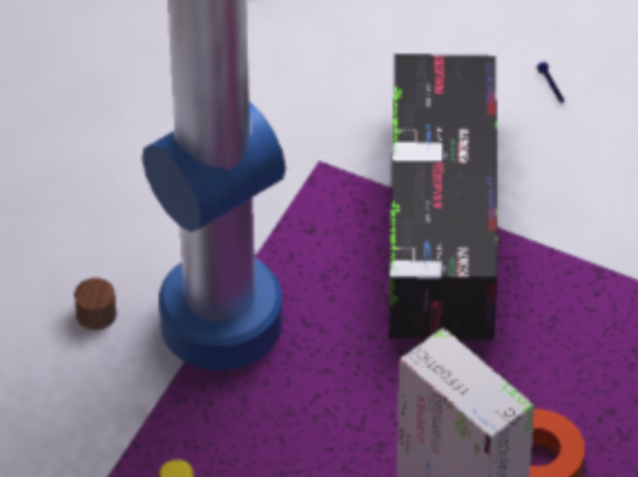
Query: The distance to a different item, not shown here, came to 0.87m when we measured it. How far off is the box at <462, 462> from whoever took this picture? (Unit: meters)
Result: Around 2.1m
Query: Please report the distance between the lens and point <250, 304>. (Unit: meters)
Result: Around 2.3m
